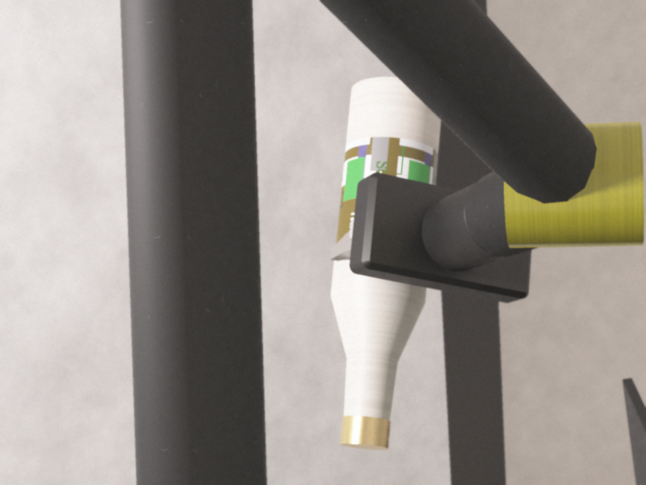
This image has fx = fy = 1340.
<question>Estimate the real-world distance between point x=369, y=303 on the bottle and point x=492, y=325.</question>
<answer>Looks like 232.4 cm.</answer>
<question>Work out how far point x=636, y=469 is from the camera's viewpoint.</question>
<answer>Roughly 107.1 cm from the viewpoint.</answer>
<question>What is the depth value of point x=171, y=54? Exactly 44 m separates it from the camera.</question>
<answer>I think there's been a mix-up: it looks like 44 cm, not 44 m.</answer>
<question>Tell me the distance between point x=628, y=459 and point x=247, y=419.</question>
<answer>Just about 290.3 cm.</answer>
